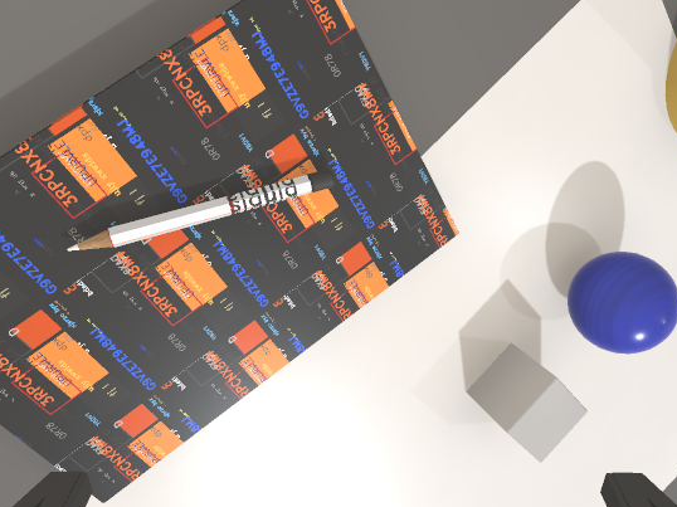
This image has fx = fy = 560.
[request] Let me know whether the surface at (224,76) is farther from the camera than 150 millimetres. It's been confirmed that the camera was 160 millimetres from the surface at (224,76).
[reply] Yes
